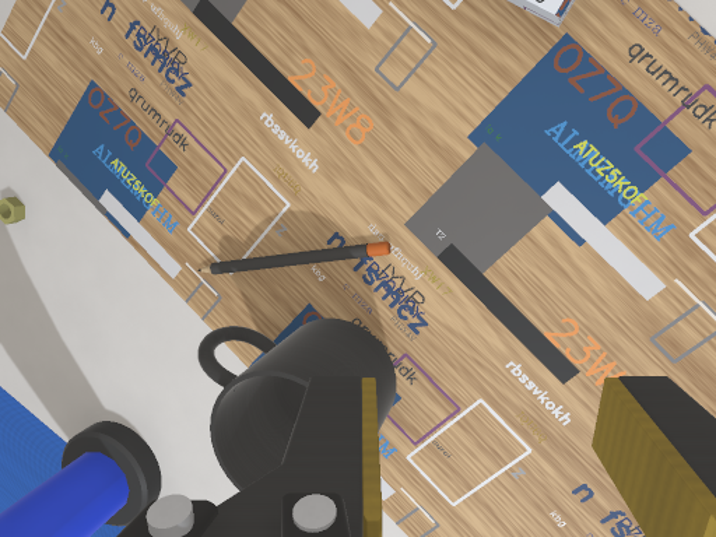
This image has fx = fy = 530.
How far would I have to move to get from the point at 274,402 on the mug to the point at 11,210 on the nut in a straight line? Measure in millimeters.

267

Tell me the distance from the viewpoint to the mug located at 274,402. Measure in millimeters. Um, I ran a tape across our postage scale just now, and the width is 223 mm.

376

